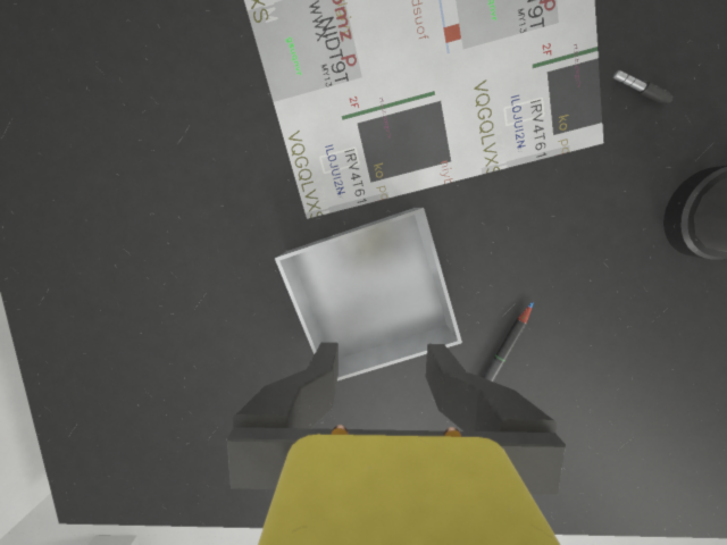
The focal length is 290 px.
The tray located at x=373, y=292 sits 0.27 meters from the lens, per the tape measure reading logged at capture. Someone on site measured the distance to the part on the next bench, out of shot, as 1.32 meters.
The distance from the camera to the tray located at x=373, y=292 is 0.27 meters.
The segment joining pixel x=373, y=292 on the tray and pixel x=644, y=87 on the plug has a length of 0.27 meters.
